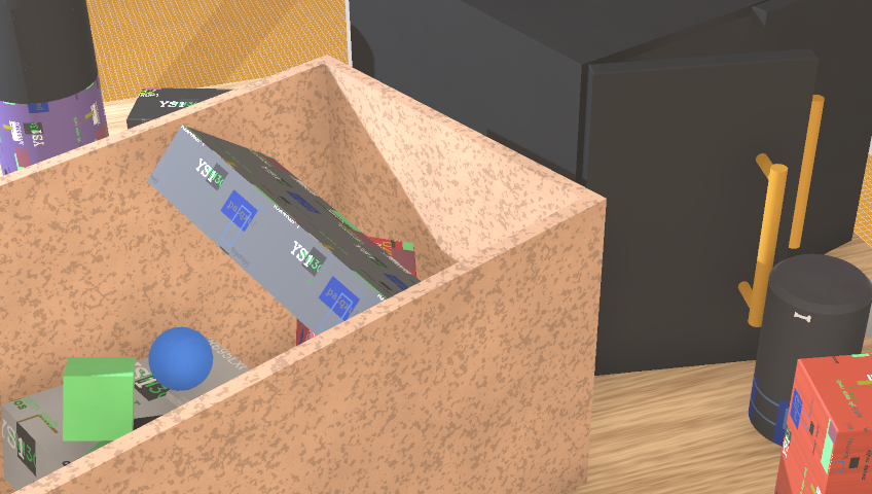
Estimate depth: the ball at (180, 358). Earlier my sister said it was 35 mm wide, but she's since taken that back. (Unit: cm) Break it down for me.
Physical size ~ 3.8 cm
Edge pixels: (149, 359), (212, 359)
Size in the image = 212 - 149 = 63 px
Focal length ~ 1330 px
Depth = focal length * physical size / size in the image = 1330 * 3.8 / 63 = 80.2 cm
